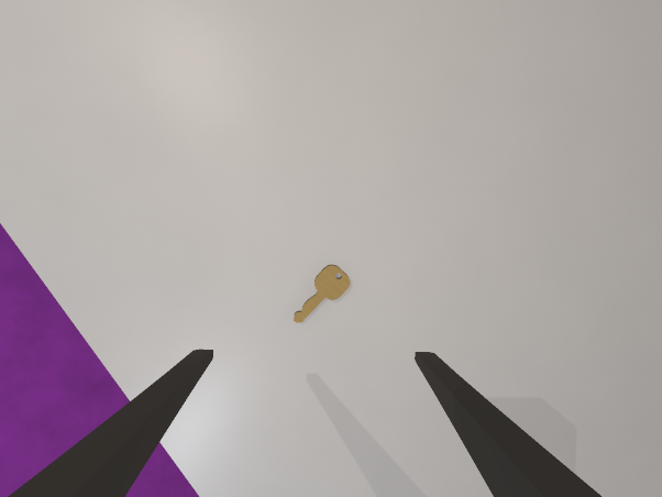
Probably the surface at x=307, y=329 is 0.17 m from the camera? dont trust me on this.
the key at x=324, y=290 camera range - 0.169 m
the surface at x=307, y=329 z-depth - 0.176 m
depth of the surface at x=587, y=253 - 0.179 m
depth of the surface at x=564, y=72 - 0.161 m
